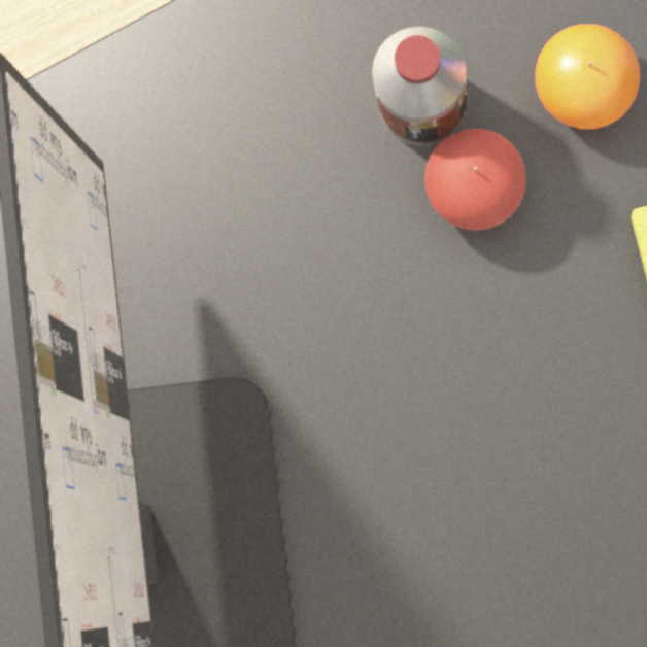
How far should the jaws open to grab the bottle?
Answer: approximately 0.2 ft
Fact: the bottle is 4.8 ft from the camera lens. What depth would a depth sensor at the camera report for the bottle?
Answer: 4.8 ft
